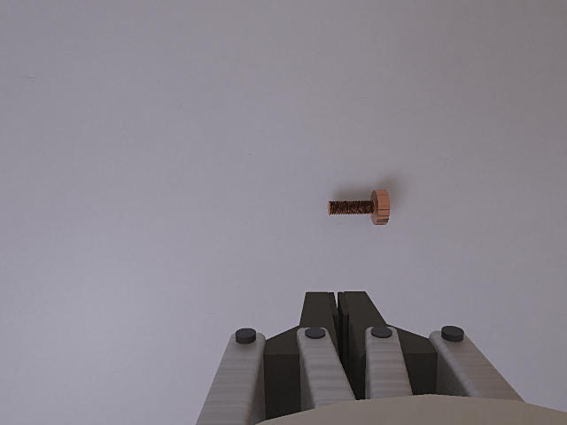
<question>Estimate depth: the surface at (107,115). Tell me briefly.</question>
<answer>Around 235 mm.</answer>
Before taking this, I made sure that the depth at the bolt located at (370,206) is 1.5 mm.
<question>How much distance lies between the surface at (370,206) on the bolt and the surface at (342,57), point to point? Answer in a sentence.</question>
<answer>That's roughly 81 mm.</answer>
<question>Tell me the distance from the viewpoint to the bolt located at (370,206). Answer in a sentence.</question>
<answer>I think there's been a mix-up: it looks like 236 mm, not 1.5 mm.</answer>
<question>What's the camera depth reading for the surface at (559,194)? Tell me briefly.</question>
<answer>Close to 253 mm.</answer>
